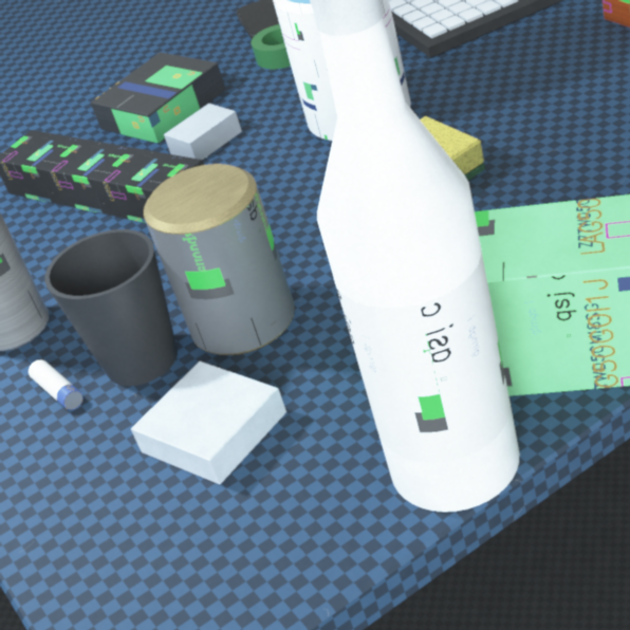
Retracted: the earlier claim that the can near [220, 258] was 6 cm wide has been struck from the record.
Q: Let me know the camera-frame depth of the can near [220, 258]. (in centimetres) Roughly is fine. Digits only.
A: 78
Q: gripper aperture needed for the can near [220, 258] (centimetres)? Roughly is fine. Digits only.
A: 7
